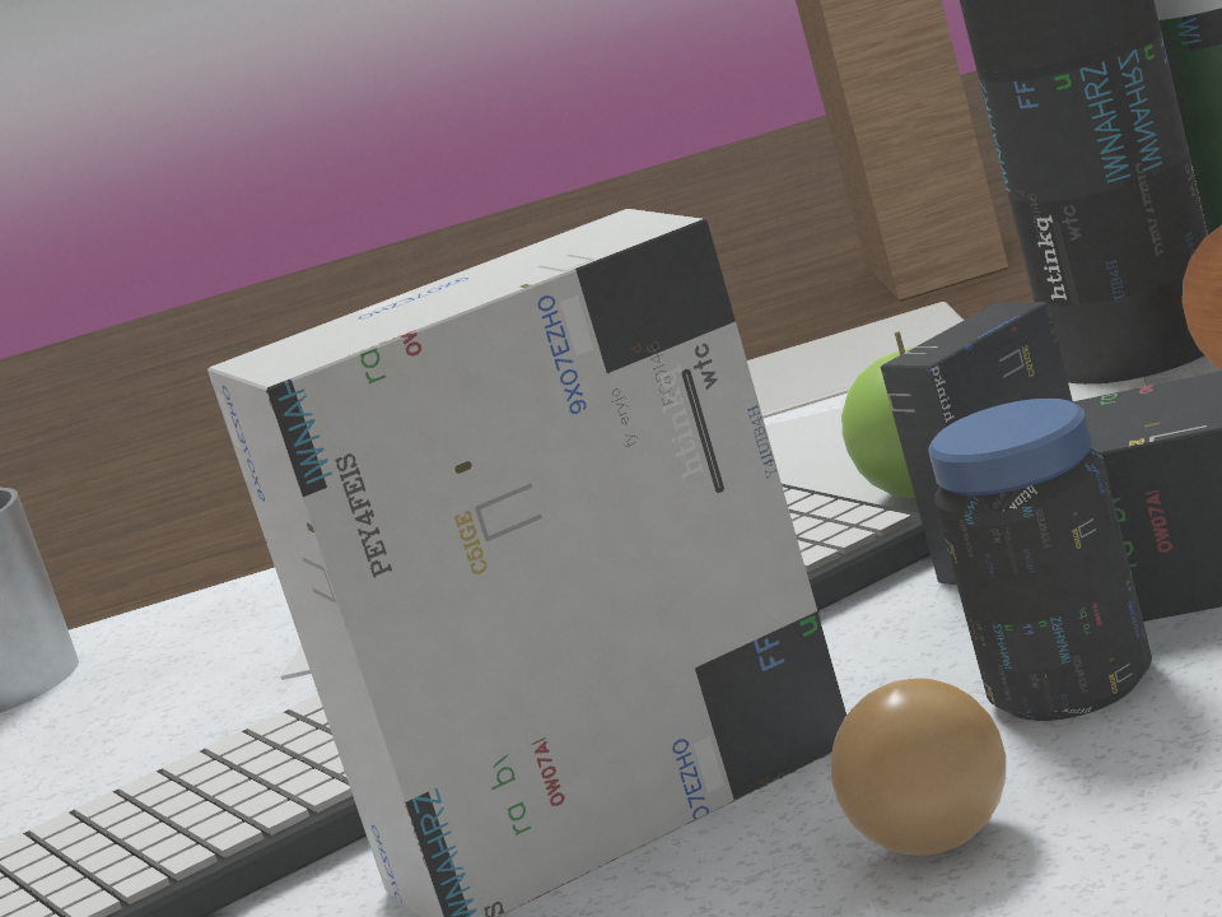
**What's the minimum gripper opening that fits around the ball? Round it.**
6cm

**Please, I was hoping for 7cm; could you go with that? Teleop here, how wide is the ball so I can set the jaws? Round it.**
6cm

